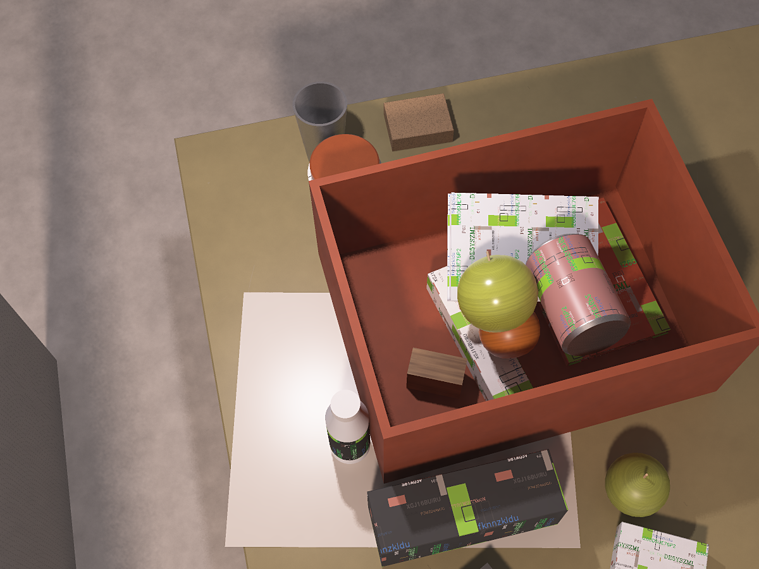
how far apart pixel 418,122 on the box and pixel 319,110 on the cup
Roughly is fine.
13 cm

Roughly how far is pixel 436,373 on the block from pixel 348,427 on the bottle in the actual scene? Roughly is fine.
14 cm

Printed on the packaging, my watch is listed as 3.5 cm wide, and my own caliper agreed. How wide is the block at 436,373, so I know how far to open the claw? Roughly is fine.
6 cm

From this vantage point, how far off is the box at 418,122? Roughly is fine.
124 cm

